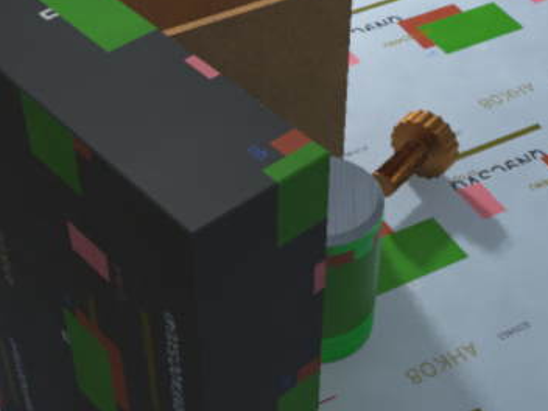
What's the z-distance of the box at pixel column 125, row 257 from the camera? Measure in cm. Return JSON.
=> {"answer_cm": 39.6}
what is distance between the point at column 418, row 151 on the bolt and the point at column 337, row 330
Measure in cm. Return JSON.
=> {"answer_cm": 17.2}
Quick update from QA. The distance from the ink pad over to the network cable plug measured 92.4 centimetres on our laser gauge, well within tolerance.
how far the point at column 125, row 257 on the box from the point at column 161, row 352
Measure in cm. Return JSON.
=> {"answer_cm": 4.1}
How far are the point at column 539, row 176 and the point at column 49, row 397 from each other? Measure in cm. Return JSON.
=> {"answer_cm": 40.7}
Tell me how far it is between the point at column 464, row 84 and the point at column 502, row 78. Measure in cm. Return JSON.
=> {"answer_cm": 3.1}
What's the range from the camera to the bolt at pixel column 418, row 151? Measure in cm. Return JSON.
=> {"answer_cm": 78.3}
